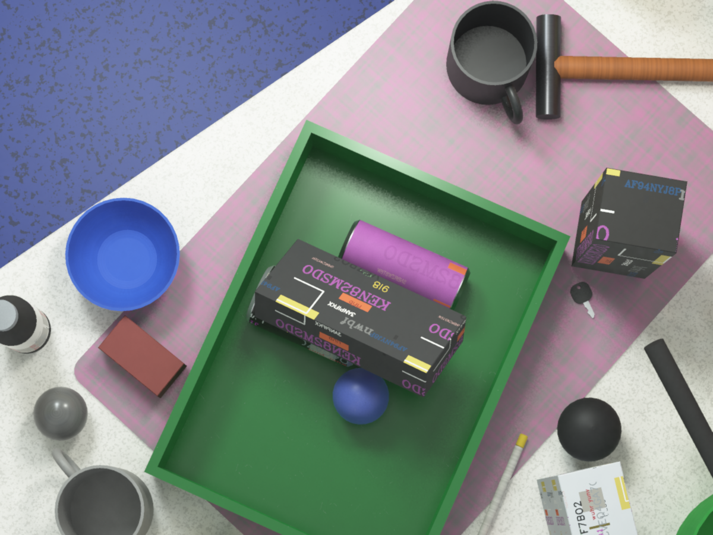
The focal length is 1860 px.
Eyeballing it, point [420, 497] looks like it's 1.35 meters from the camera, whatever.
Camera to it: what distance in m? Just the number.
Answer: 1.96
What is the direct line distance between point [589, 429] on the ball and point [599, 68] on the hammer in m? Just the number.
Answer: 0.39
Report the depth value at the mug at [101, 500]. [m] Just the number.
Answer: 1.96
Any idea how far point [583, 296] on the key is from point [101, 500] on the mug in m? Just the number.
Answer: 0.56
